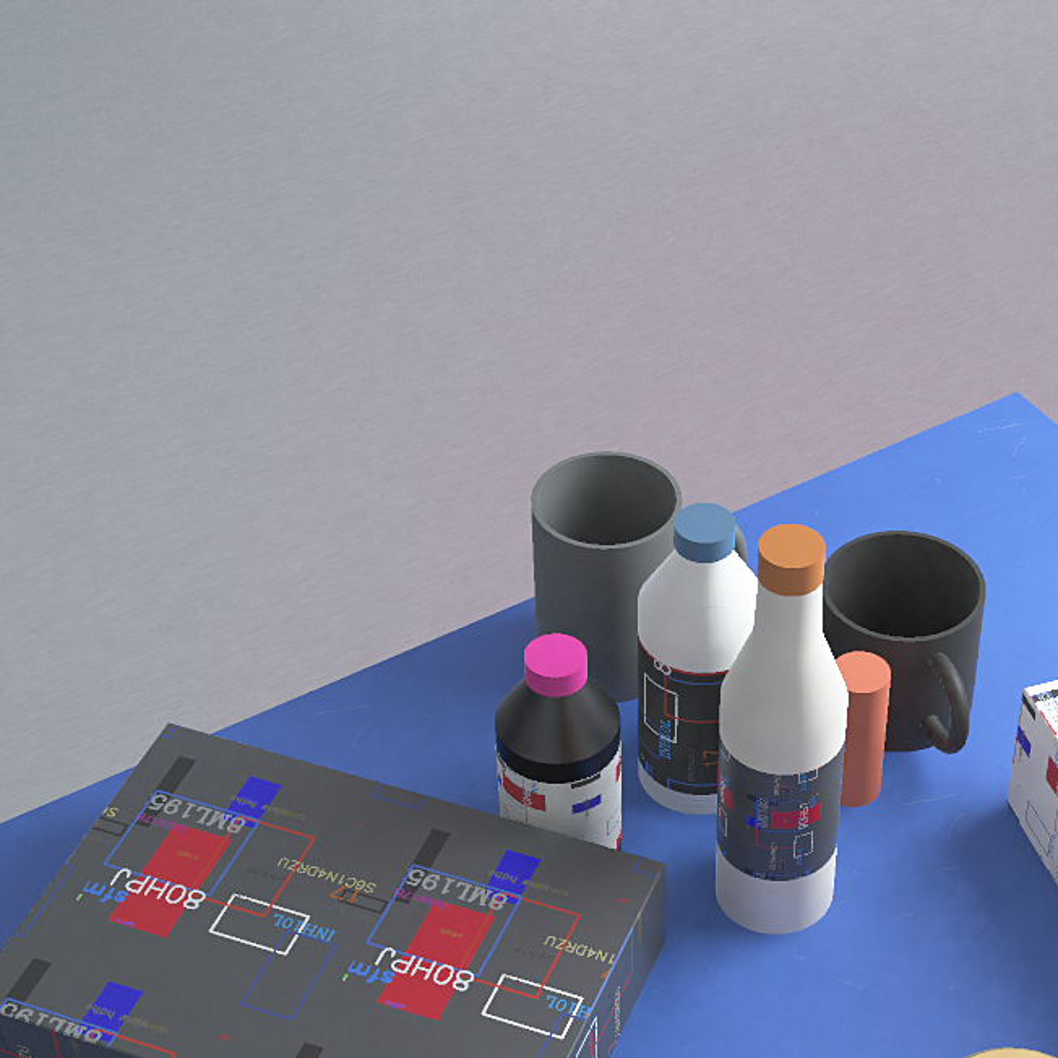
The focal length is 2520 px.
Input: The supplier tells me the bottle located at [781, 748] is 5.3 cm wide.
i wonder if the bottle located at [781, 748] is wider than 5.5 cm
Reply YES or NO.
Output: NO.
